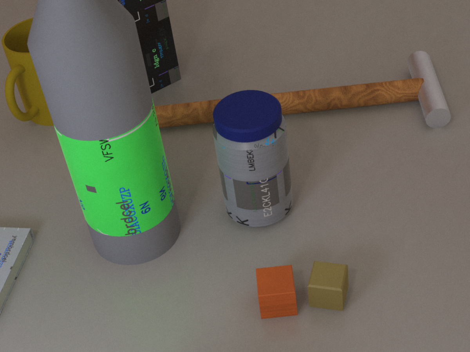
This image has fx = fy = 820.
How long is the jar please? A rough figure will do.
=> approx. 13 centimeters
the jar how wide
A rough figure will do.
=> approx. 7 centimeters
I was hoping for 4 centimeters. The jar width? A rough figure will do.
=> approx. 7 centimeters
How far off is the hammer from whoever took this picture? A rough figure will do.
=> approx. 90 centimeters
